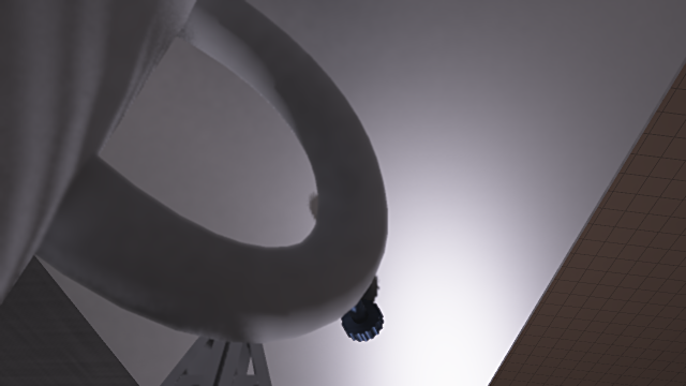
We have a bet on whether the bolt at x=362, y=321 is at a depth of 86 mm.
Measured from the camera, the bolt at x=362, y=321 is 149 mm away.
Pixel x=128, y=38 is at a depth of 43 mm.
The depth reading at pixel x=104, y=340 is 181 mm.
